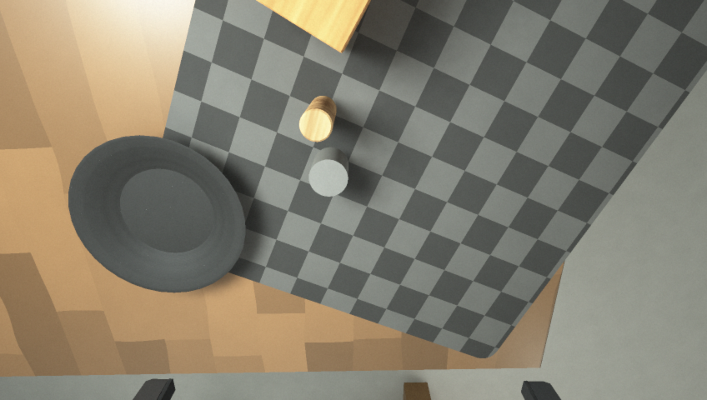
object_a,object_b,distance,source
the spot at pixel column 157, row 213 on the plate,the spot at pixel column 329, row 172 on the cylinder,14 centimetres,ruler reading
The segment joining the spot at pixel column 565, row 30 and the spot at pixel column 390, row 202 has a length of 15.8 centimetres.
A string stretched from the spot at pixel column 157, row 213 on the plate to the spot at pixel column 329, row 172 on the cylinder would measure 14 centimetres.
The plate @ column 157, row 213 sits 28 centimetres from the camera.
